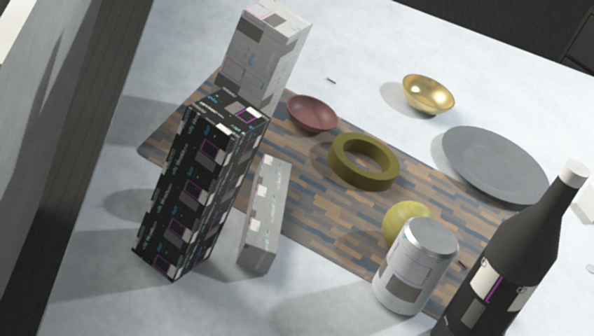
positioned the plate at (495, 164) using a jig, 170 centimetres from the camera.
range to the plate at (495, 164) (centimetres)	170
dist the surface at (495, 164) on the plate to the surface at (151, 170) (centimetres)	59.8
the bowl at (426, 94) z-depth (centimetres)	179.2
